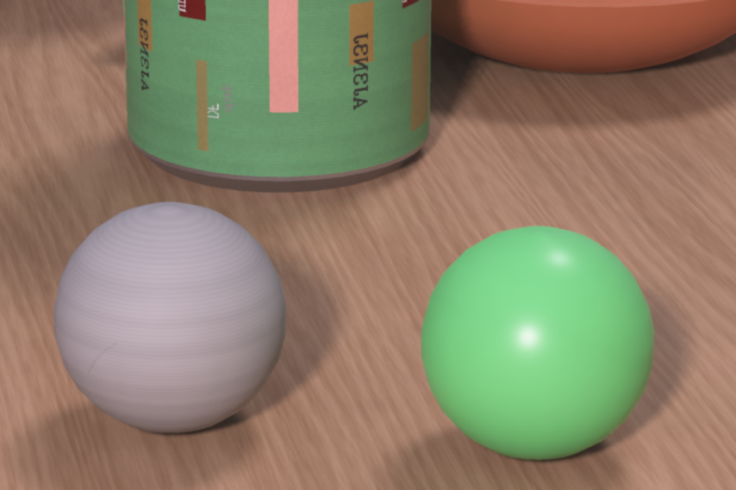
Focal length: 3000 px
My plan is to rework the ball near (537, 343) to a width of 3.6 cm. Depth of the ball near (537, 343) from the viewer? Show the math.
Real size ≈ 3.9 cm
Edges: (455, 425), (620, 260)
Size in pixels = √((620 − 455)² + (425 − 260)²) = 233 px
Depth = focal length × real size ÷ size in pixels = 3000 × 3.9 ÷ 233 = 50.2 cm
